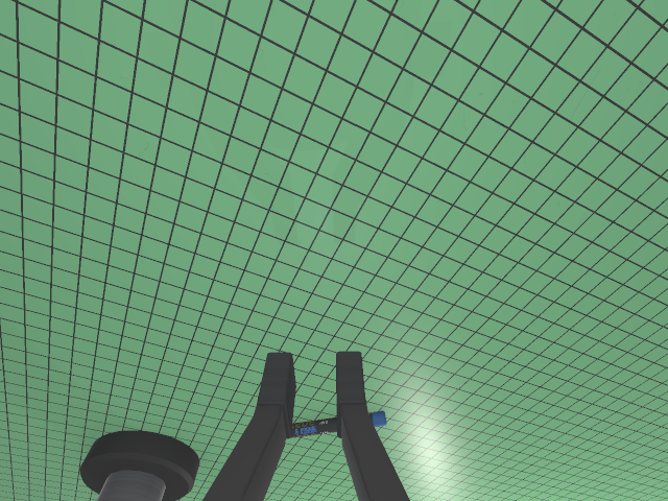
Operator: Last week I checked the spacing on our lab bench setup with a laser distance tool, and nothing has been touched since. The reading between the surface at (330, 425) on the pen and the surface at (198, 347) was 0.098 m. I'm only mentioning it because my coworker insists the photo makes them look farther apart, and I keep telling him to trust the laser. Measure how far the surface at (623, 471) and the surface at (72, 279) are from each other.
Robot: 0.407 m
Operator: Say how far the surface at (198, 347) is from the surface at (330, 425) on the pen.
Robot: 0.098 m
